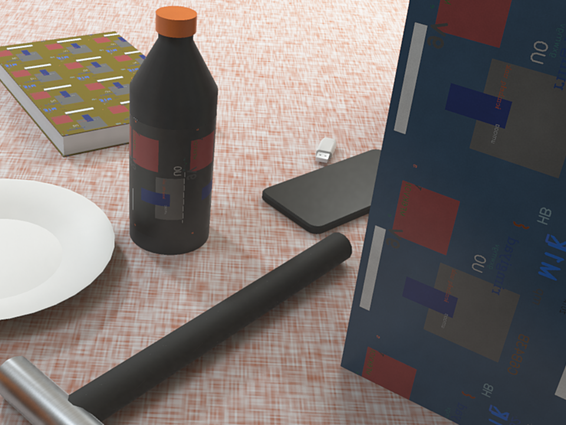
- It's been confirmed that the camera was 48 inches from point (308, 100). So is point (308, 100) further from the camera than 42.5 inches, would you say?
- Yes
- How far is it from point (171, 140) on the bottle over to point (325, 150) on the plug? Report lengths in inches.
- 12.8 inches
